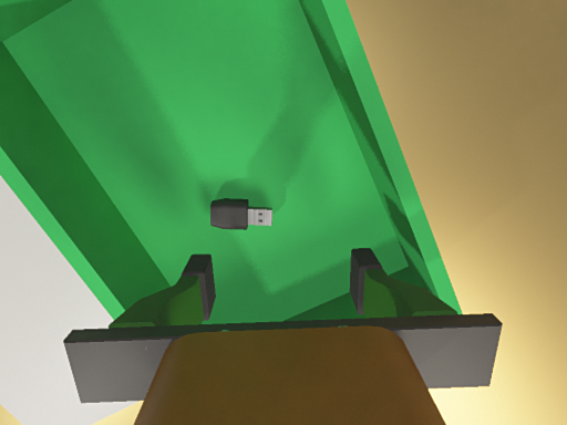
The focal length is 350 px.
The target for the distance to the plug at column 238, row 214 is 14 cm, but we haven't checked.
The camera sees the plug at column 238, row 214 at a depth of 16.7 cm.
